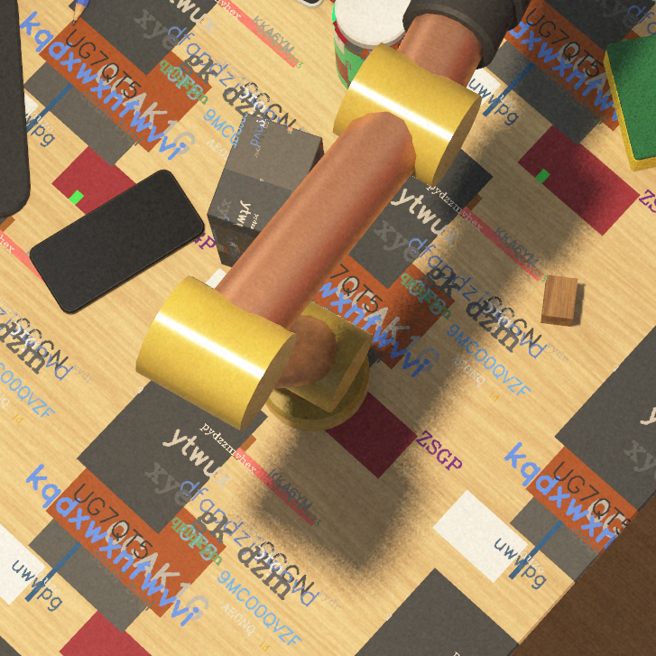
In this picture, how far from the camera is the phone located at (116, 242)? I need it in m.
2.07
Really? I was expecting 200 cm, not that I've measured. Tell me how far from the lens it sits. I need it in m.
2.07
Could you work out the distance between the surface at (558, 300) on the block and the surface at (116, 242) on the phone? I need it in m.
0.39
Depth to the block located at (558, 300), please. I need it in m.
2.03
